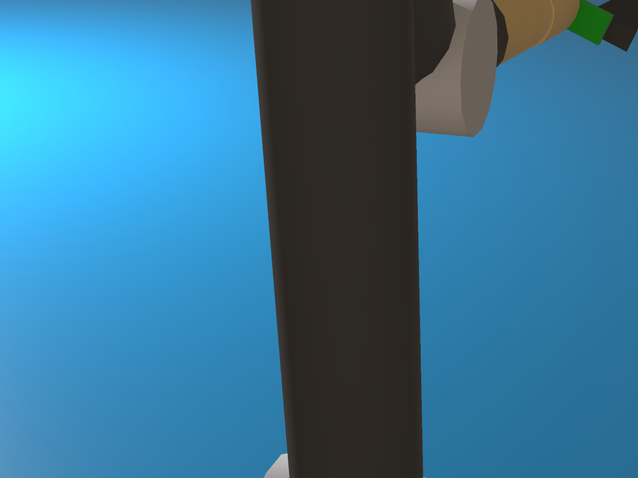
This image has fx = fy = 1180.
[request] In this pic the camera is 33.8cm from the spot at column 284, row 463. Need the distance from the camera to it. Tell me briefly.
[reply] Based on your figure, 33.8cm.
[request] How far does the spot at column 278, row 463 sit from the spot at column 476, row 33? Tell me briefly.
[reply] Straight line: 15.6cm.
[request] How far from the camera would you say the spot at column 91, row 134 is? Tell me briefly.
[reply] 108.8cm from the camera.
